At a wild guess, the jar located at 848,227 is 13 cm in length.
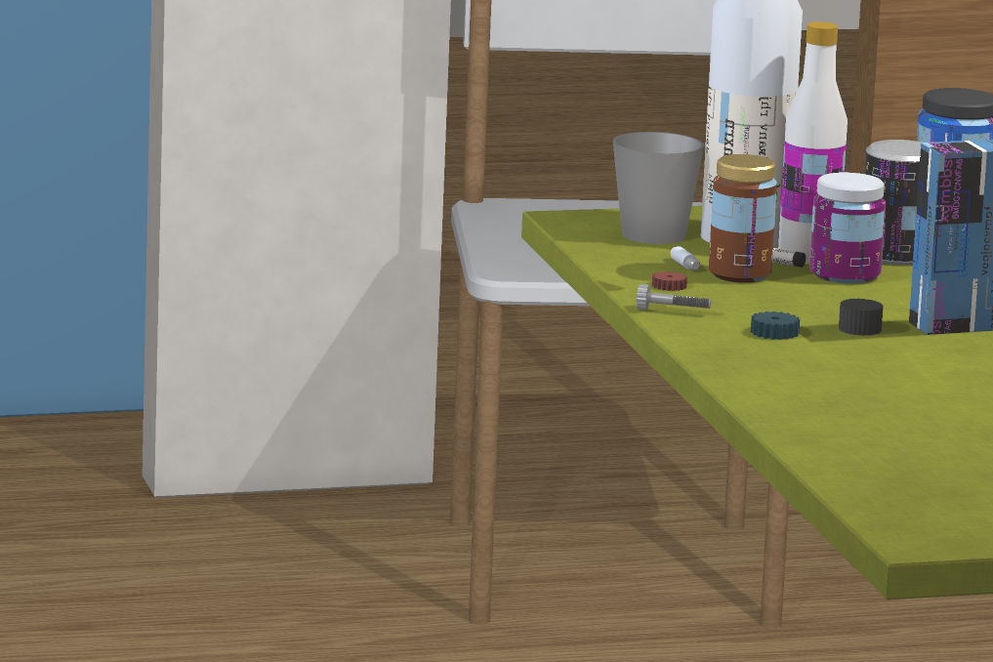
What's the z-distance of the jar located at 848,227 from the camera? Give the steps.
Actual size ≈ 10.5 cm
Endpoints: (844, 282), (851, 173)
Size in pixels = √((851 - 844)² + (282 - 173)²) = 109 px
Focal length ≈ 4350 px
Depth = focal length × actual size / size in pixels = 4350 × 10.5 / 109 = 419.0 cm
